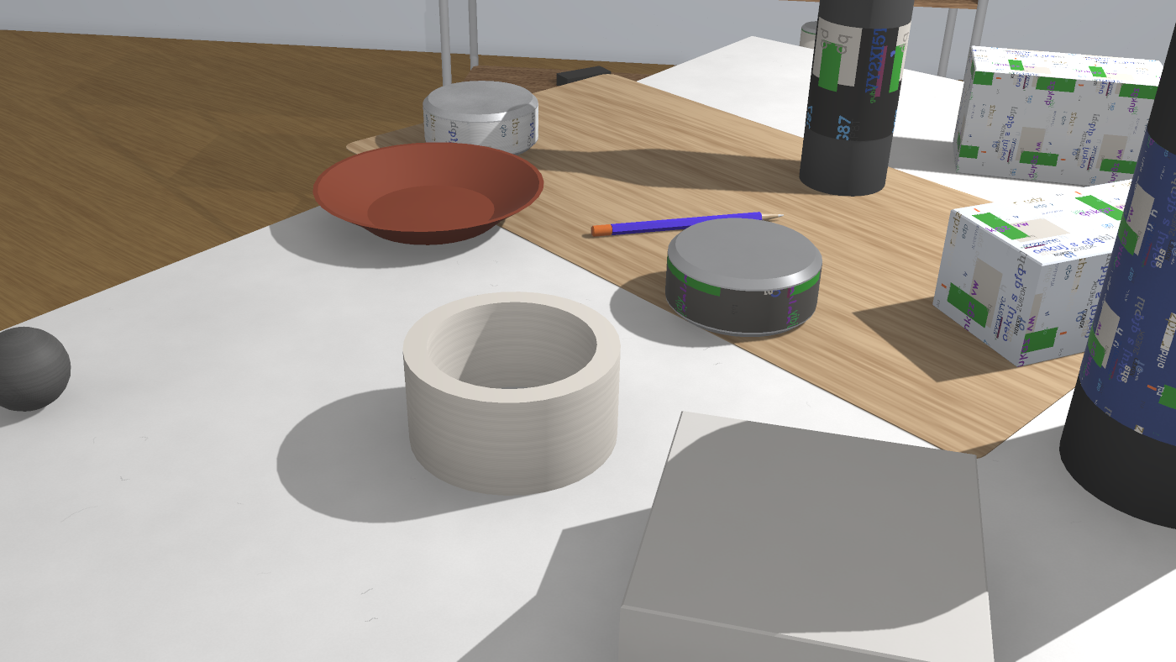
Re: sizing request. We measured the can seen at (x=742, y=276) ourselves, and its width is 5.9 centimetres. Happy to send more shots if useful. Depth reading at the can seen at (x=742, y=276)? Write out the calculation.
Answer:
Physical size ~ 5.9 cm (as stated)
Opposite edges: (666, 273), (819, 282)
Size in the image = sqrt((819 - 666)**2 + (282 - 273)**2) = 153 px
Focal length ~ 1140 px
Distance from the camera = focal length * physical size / size in the image = 1140 * 5.9 / 153 = 44.0 cm
